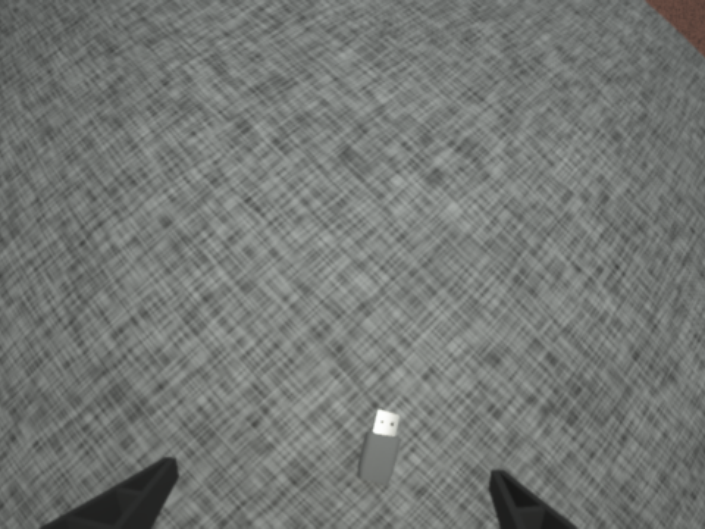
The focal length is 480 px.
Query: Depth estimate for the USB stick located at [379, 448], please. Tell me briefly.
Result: Maybe 0.229 metres.
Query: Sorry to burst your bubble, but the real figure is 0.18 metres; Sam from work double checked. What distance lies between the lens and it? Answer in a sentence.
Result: It's 0.18 metres away.
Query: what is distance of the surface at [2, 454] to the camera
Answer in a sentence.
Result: The camera is 0.166 metres from the surface at [2, 454].
